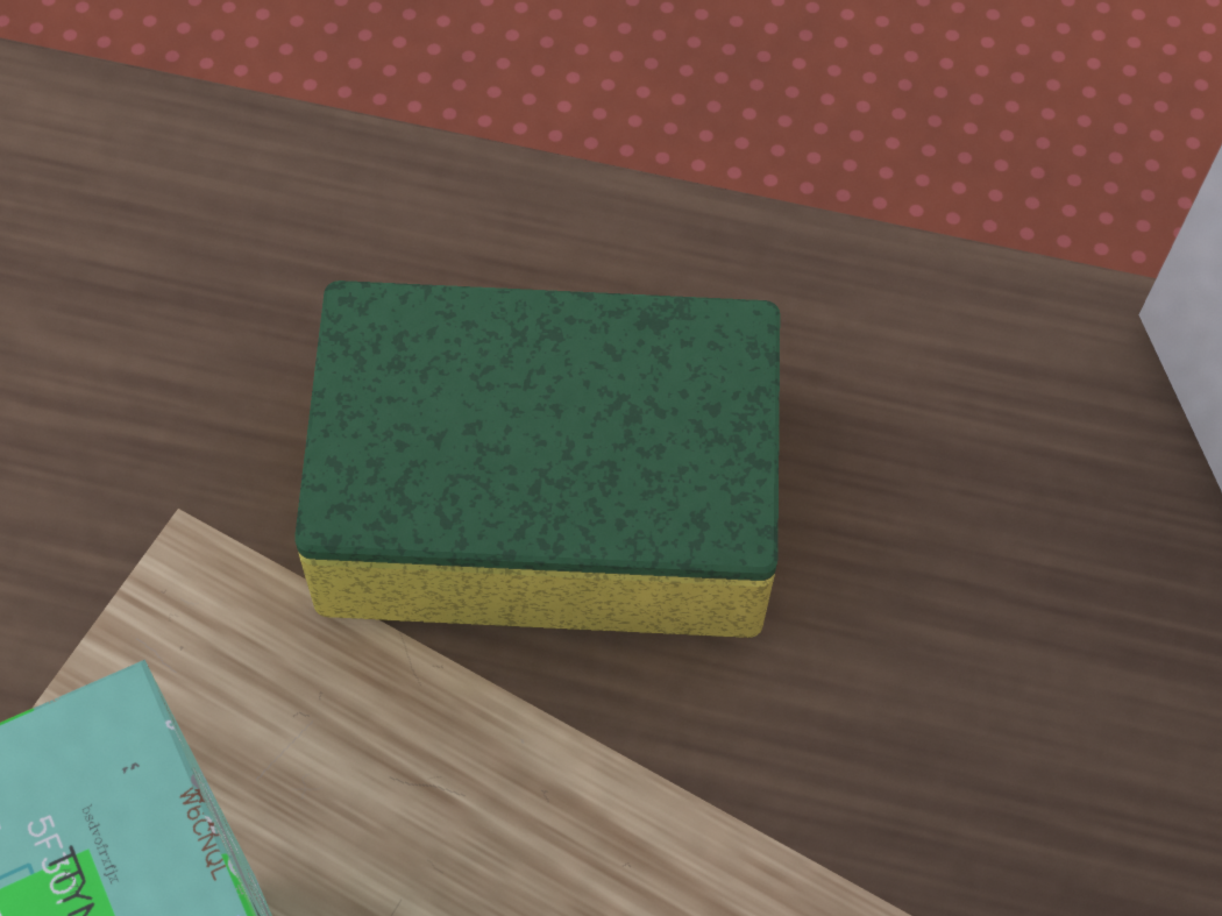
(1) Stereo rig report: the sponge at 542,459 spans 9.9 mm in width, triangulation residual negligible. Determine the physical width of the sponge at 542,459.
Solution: It looks closer to 9.9 centimetres, so I'd double-check that 9.9 mm.
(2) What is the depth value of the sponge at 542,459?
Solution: About 43.9 centimetres.
